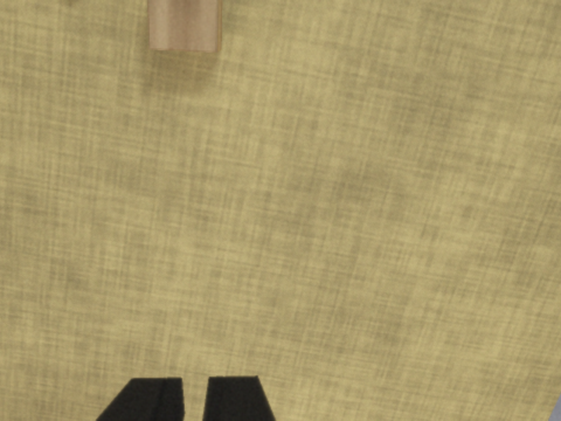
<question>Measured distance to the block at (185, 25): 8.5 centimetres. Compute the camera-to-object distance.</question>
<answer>8.5 centimetres.</answer>
